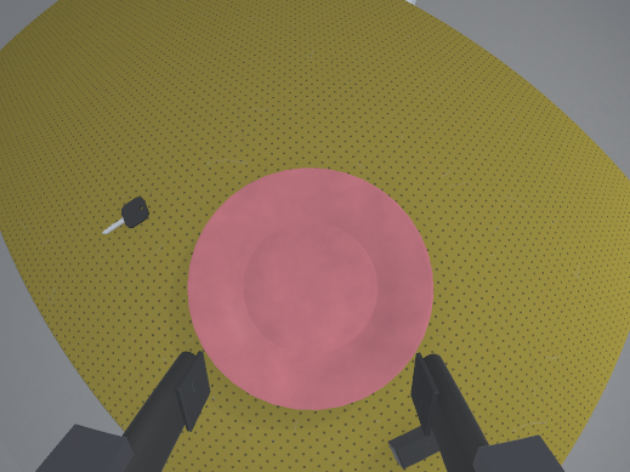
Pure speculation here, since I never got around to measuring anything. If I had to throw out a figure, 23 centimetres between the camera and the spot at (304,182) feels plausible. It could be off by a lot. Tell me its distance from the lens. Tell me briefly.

The depth is 29.8 centimetres.

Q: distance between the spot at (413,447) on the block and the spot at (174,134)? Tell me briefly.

That's roughly 36.9 centimetres.

